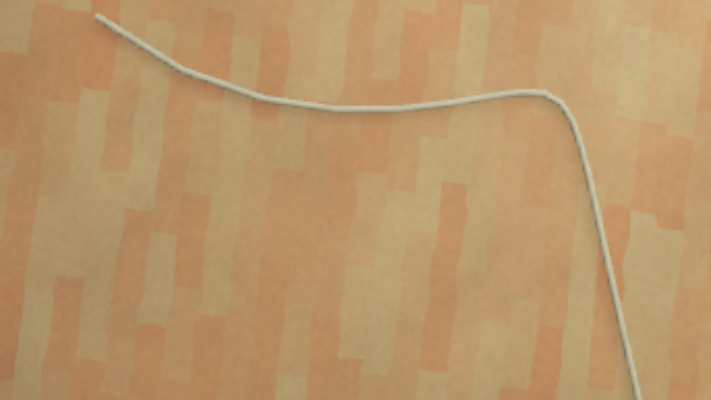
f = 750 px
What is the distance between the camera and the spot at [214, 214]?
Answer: About 37.5 centimeters from the camera.
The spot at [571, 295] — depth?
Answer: Depth: 36 centimeters.
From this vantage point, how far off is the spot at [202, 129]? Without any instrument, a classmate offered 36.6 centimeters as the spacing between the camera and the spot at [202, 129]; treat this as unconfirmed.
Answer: 38 centimeters.
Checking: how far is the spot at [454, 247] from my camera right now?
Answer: Approximately 36.6 centimeters.
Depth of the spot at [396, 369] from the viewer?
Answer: The camera is 36.1 centimeters from the spot at [396, 369].
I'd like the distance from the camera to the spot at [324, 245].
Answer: Its depth is about 37 centimeters.
